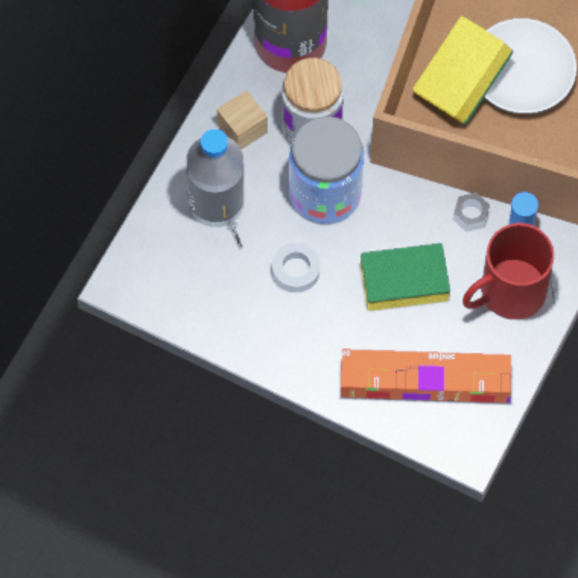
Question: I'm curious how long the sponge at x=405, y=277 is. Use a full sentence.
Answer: The true length of the sponge at x=405, y=277, not its pixel size, is 0.1 meters.

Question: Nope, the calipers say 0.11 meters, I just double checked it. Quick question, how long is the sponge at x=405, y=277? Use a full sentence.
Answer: The overall length of the sponge at x=405, y=277 works out to 0.11 meters.

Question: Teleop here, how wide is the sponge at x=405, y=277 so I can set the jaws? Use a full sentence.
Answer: Measured across, the sponge at x=405, y=277 comes to 0.08 meters.

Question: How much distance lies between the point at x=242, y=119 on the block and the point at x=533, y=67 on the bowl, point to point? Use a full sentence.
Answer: In the real scene, the point at x=242, y=119 on the block and the point at x=533, y=67 on the bowl are separated by 0.41 meters, point to point.

